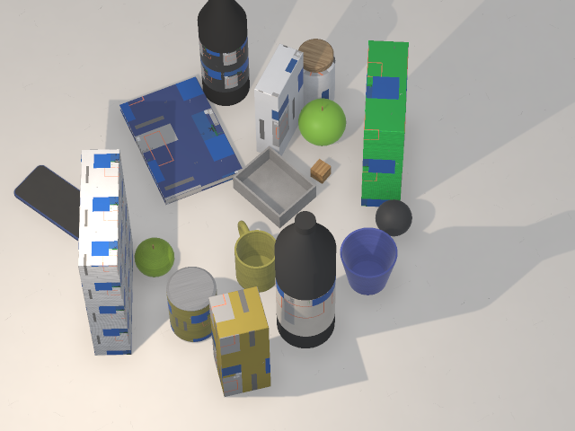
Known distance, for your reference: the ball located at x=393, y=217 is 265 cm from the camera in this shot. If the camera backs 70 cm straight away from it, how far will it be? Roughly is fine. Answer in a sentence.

It works out to 335 cm.

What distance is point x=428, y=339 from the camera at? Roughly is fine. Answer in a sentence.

Along the camera's viewing axis, point x=428, y=339 is 262 cm out.

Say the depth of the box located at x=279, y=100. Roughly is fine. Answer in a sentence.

The distance between the lens and the box located at x=279, y=100 is 263 cm.

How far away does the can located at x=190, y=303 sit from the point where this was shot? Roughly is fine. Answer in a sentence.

Relative to the camera, the can located at x=190, y=303 sits at a depth of 255 cm.

